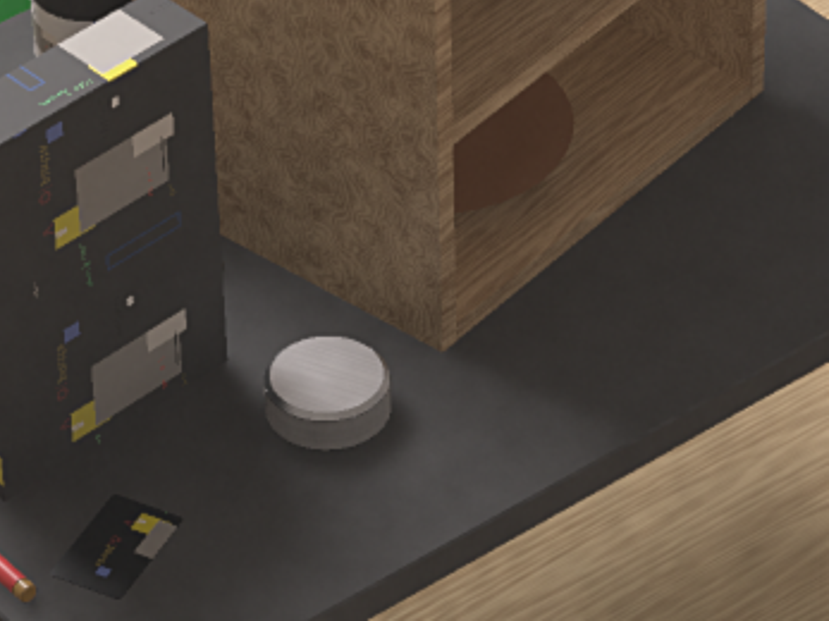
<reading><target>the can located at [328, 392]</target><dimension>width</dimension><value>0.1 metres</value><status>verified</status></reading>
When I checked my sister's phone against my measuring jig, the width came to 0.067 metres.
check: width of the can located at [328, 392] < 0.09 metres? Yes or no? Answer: no
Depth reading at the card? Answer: 3.8 metres
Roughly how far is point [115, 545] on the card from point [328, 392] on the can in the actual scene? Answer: 0.22 metres
